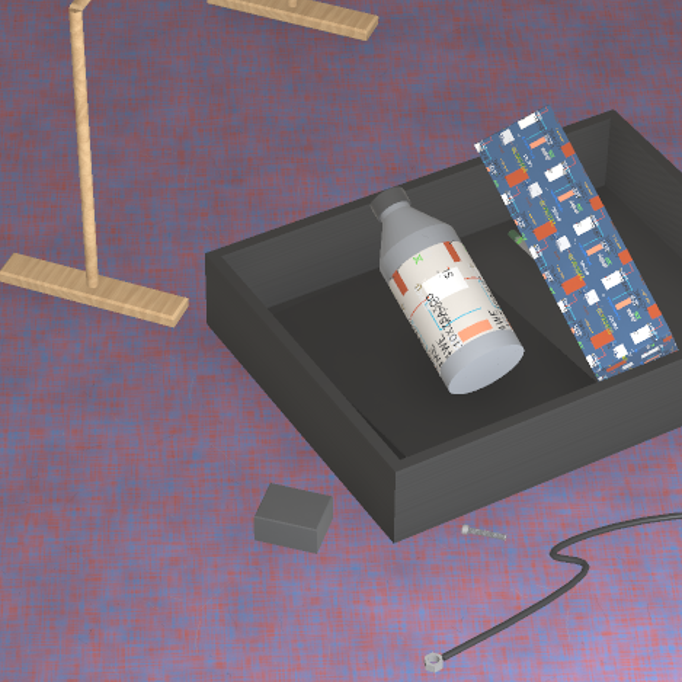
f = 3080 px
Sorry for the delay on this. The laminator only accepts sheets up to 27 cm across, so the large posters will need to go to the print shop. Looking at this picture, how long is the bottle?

18 cm

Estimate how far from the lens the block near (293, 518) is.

234 cm

